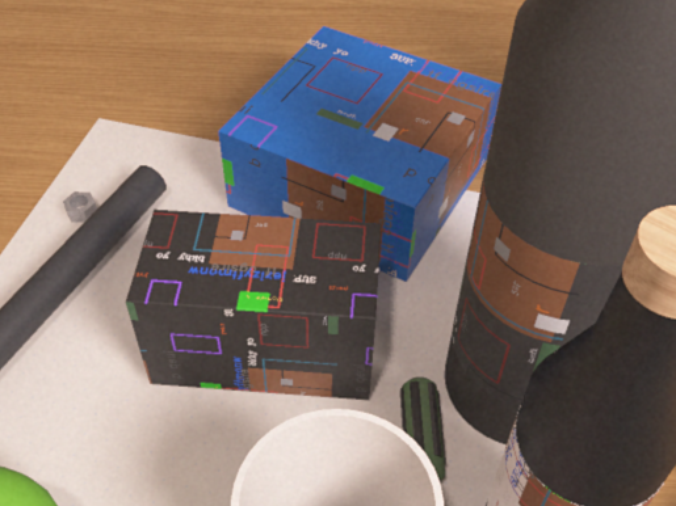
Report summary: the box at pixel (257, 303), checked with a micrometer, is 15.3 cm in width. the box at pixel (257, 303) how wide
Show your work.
Actual span = 15.3 cm (from the question)
There's nothing to calculate: the width is 15.3 cm.
